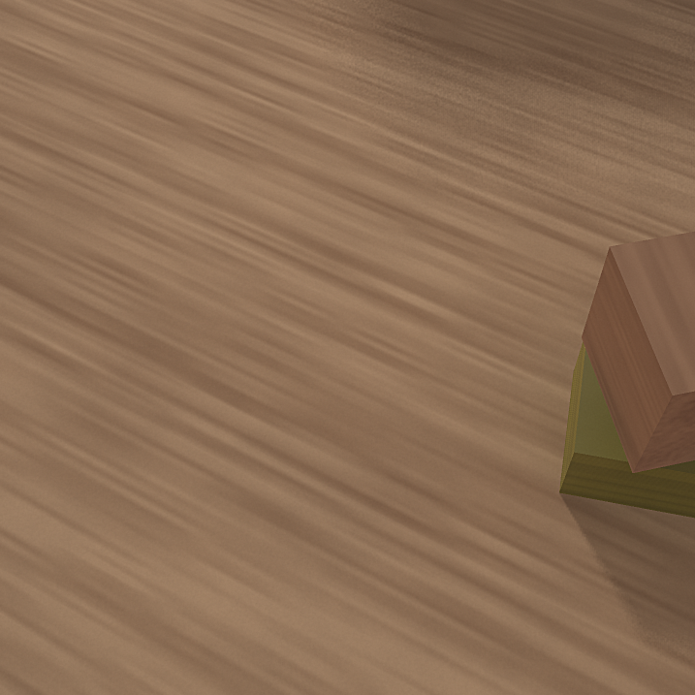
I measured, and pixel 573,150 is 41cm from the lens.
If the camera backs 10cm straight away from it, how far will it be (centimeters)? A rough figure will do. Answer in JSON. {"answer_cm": 51}
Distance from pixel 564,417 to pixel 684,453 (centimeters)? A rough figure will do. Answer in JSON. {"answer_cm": 6}
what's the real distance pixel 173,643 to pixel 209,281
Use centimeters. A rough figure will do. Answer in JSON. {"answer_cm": 14}
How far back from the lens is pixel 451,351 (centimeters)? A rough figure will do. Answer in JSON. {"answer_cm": 36}
